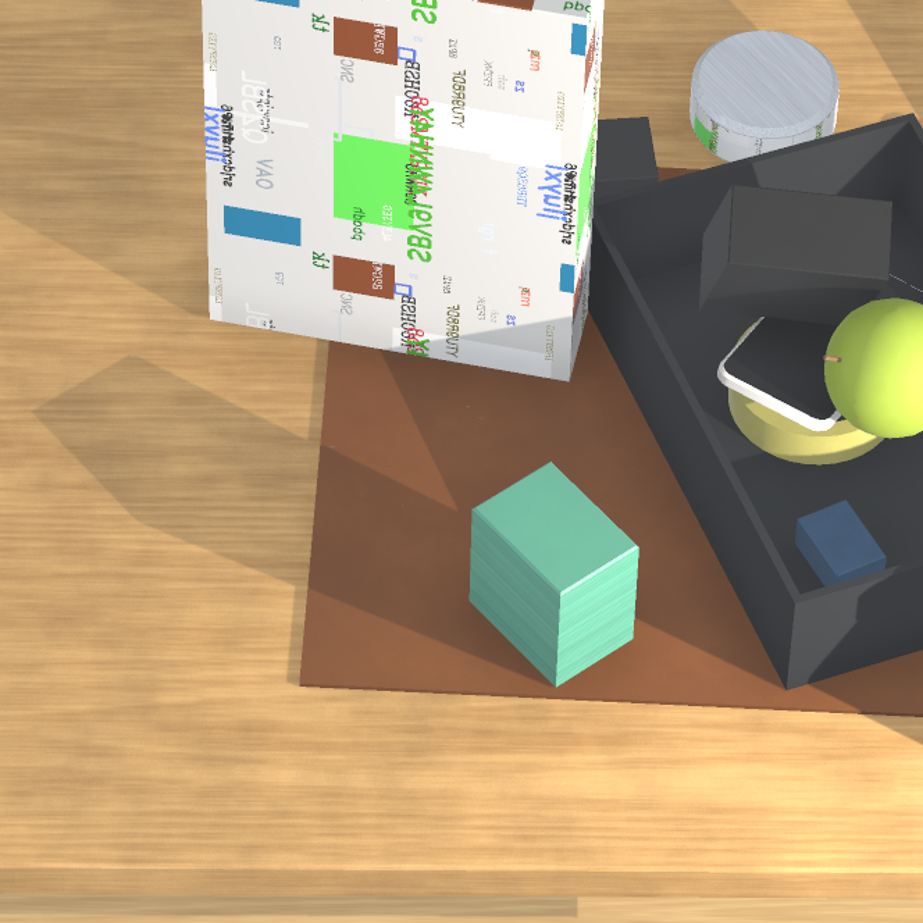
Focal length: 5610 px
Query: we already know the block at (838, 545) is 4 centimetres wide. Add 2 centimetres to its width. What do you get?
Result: 6 centimetres
